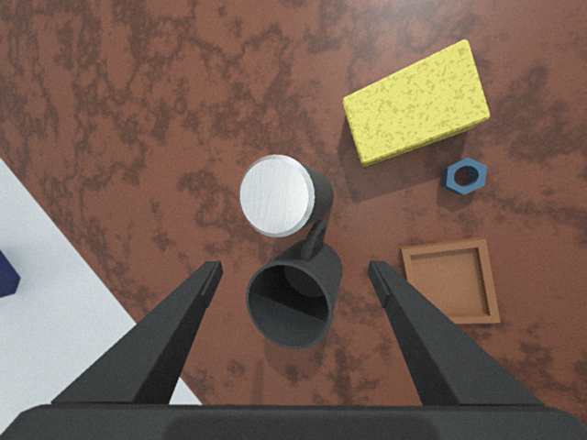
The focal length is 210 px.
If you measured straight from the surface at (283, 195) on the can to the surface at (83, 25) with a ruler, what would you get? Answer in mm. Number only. 542
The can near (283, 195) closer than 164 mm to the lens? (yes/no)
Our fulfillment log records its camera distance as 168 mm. No
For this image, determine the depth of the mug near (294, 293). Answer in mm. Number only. 302
